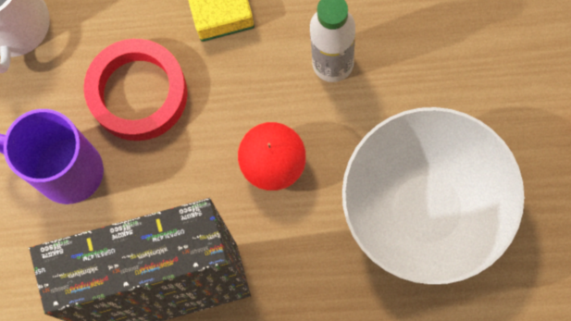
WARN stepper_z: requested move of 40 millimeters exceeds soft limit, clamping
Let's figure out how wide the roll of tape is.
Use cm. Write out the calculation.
Distance from the camera ~ 95.2 cm
Edge pixels: (90, 112), (180, 67)
Apparent size = sqrt((180 - 90)**2 + (112 - 67)**2) = 101 px
Focal length ~ 890 px
Physical size = distance from the camera * apparent size / focal length = 95.2 * 101 / 890 = 10.8 cm
